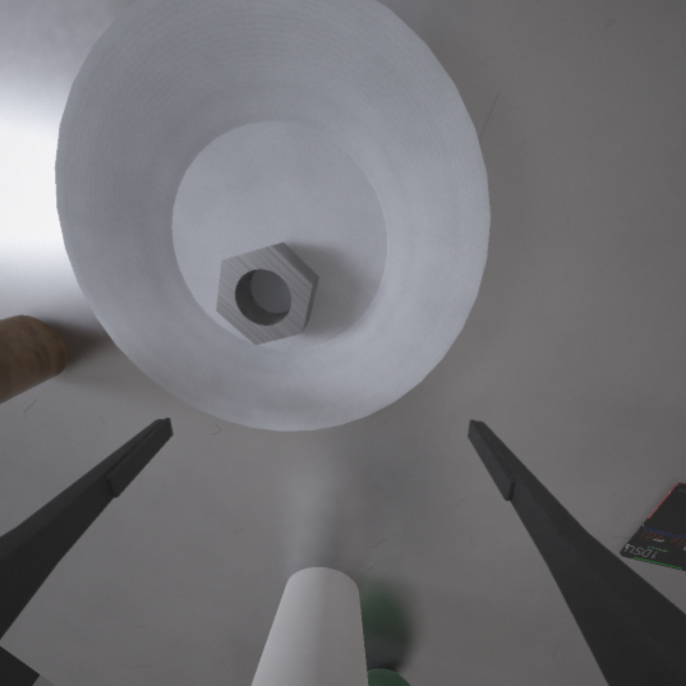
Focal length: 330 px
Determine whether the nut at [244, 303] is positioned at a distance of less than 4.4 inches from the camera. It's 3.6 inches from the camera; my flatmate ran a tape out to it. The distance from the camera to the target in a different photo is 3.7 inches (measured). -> yes
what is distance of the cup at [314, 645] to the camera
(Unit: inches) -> 4.5
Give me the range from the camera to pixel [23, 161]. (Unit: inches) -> 3.6
